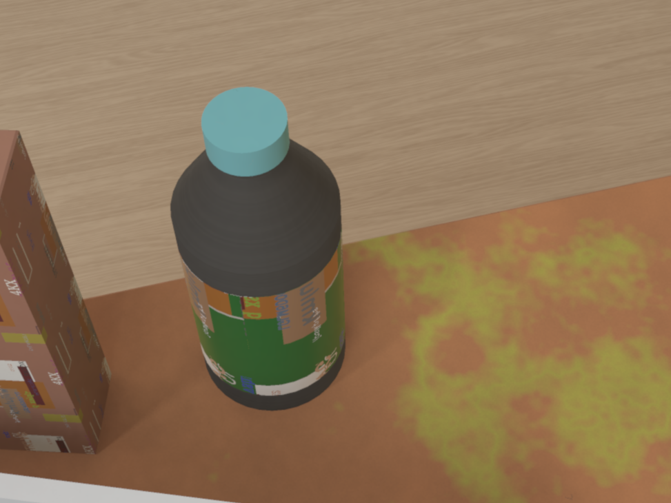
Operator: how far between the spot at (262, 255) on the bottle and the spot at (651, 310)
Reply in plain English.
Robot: Close to 21.2 centimetres.
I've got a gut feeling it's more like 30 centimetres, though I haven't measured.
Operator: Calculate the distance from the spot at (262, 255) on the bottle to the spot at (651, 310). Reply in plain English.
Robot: That's roughly 21.2 centimetres.
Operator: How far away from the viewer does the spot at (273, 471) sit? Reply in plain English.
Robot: The spot at (273, 471) sits about 51.2 centimetres away.
